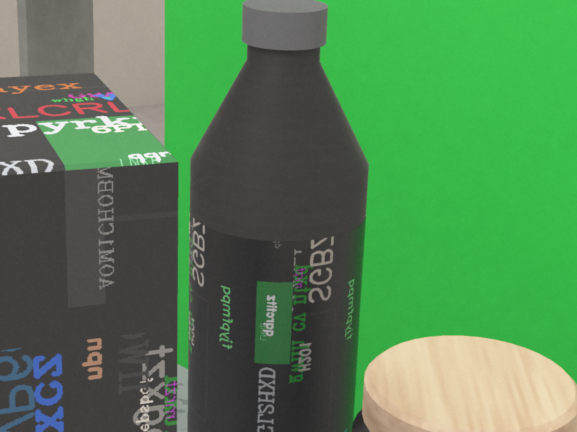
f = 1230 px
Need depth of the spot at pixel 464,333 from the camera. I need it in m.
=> 0.912 m
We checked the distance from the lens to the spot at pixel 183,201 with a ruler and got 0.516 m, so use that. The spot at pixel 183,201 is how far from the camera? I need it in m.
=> 0.516 m
